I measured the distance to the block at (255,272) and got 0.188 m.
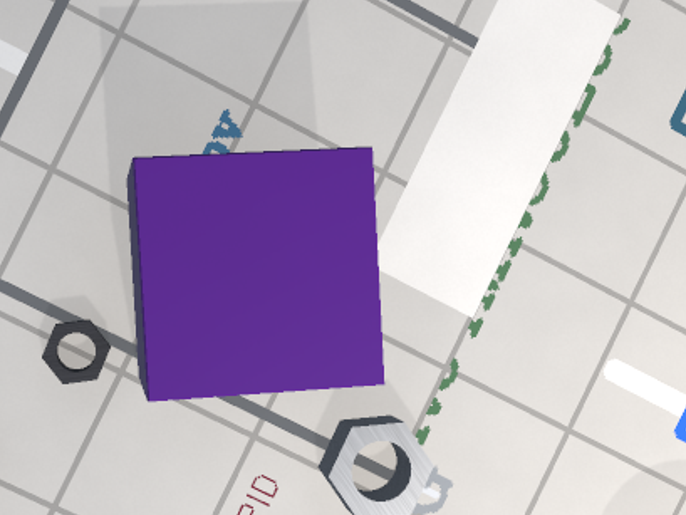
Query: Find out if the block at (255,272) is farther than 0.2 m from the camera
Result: no
